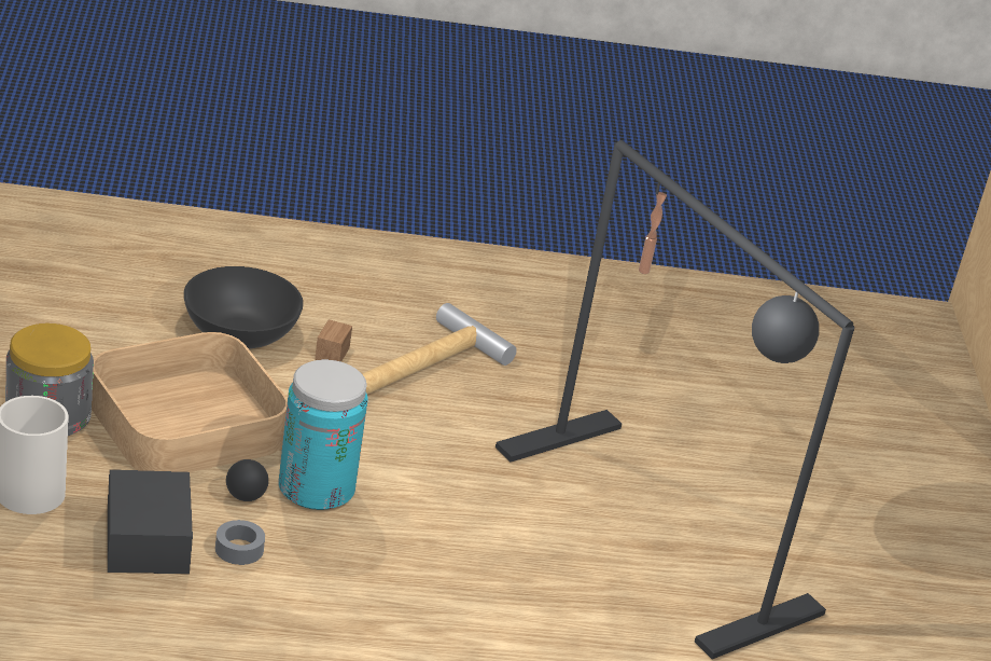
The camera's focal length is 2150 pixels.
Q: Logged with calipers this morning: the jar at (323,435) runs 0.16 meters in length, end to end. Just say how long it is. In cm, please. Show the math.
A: True span = 16.0 cm (your figure)
There's nothing to calculate: the length is 16.0 cm.
